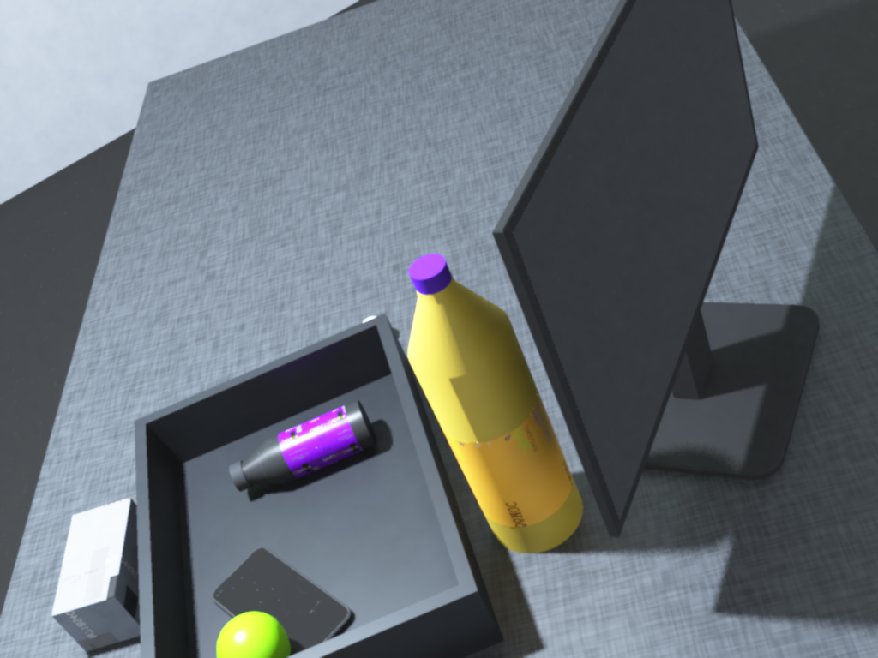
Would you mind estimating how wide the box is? Approx. 0.075 m
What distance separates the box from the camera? Approx. 1.116 m
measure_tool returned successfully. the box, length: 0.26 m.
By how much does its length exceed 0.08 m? 0.18 m
